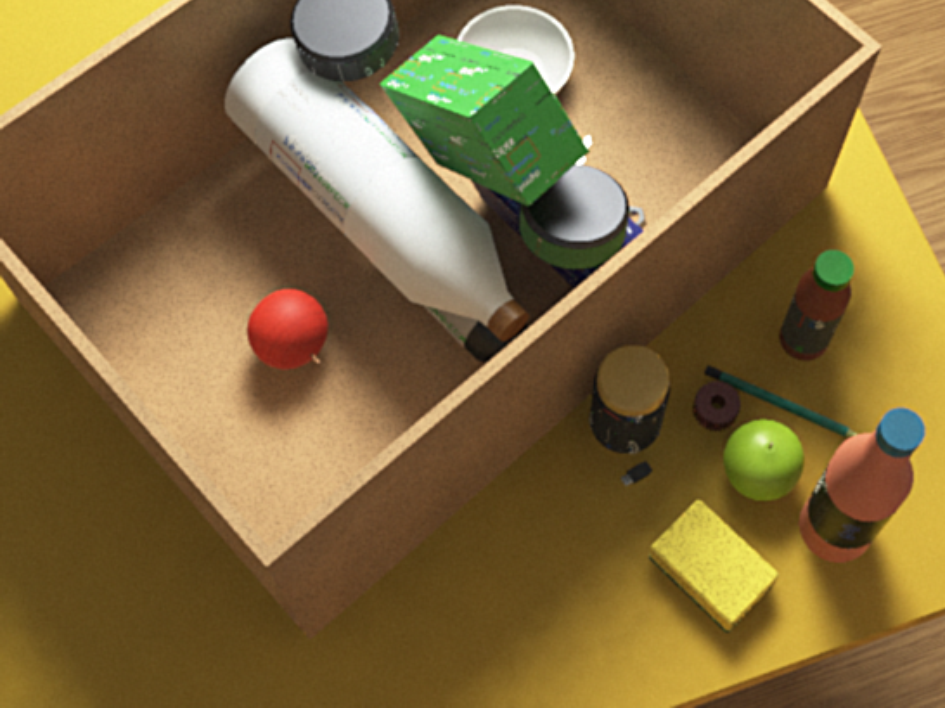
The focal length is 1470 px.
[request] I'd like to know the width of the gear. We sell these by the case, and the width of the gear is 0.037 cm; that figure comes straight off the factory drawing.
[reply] Roughly 0.037 m. The 0.037 cm figure must have the wrong number or unit.
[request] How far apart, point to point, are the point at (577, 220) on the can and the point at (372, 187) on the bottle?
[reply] It comes to 0.164 m.
